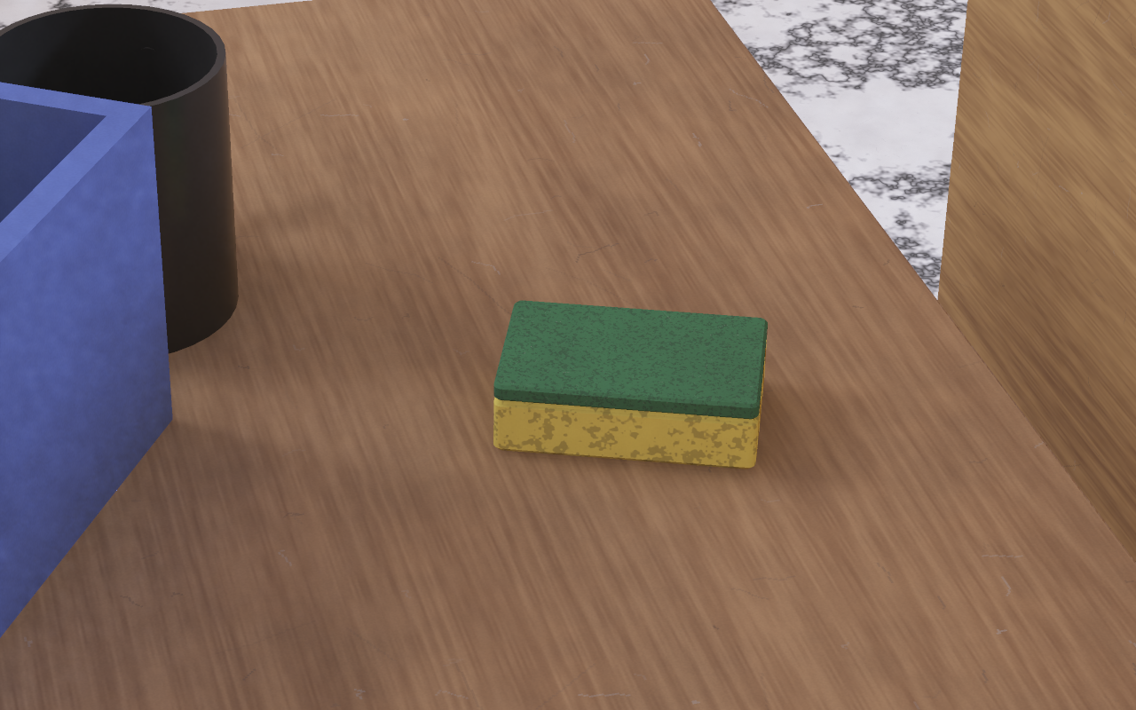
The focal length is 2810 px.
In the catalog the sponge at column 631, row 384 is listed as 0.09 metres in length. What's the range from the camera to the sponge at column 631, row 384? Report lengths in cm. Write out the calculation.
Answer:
Physical size ≈ 9.0 cm (given)
Endpoints: (497, 373), (761, 394)
Size in the image = √((761 − 497)² + (394 − 373)²) = 265 px
Depth = focal length × physical size / size in the image = 2810 × 9.0 / 265 = 95.4 cm
